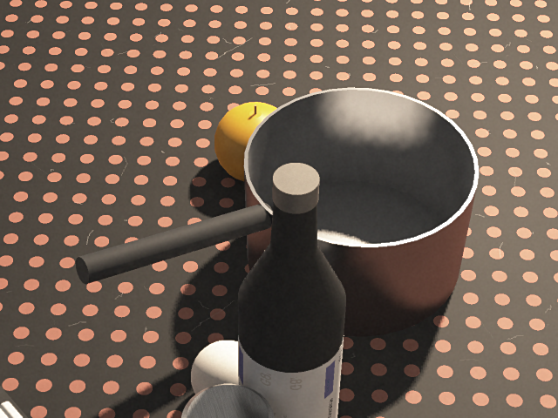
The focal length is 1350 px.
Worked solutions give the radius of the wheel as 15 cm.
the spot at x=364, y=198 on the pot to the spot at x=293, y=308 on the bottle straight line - 38 cm
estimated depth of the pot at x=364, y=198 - 128 cm
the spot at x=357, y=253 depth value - 108 cm
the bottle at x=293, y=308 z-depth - 91 cm
